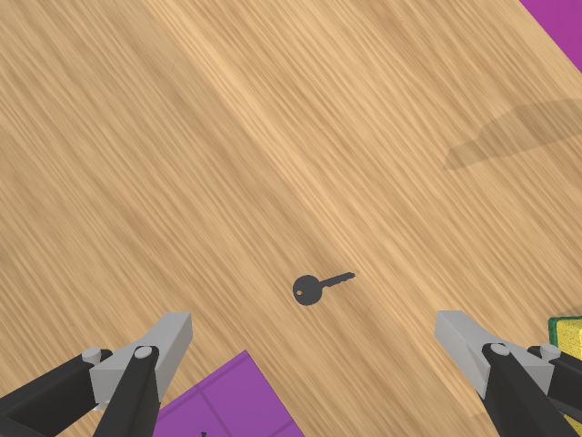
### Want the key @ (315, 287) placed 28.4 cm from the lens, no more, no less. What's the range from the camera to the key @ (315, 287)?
21.8 cm

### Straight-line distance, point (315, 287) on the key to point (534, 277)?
16.6 cm

